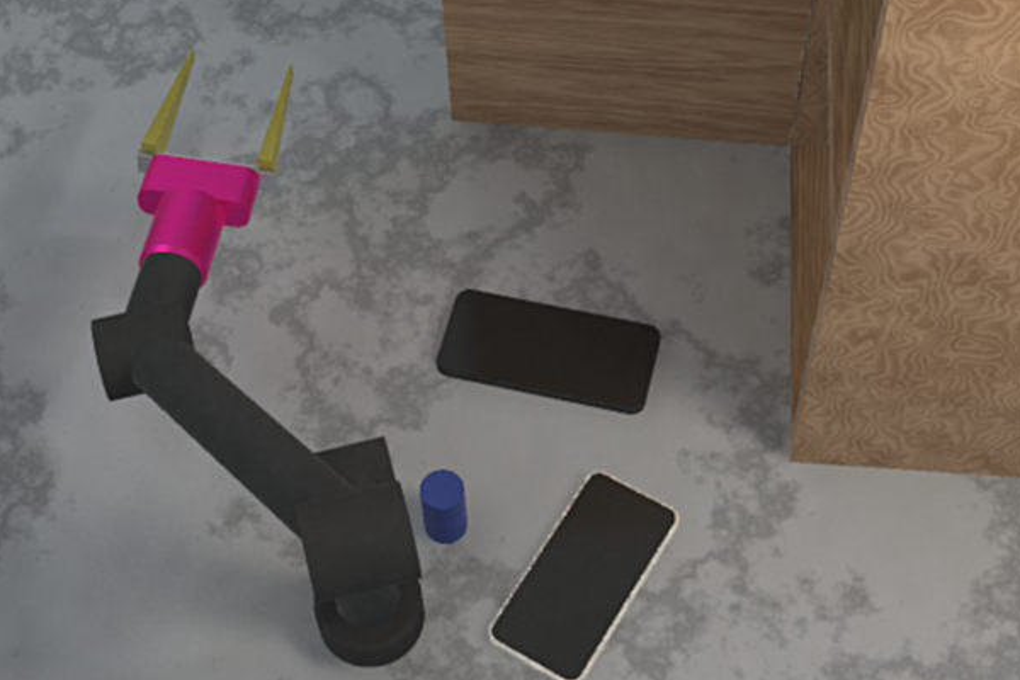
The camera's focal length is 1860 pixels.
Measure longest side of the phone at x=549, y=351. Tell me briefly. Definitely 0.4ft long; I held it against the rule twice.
Using the given value, 0.4ft.
